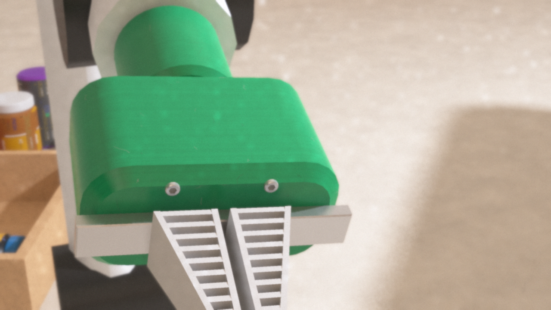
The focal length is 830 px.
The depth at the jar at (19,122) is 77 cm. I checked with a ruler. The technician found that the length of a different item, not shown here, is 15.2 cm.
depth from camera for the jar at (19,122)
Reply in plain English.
The jar at (19,122) has a depth from the camera of 77 cm.

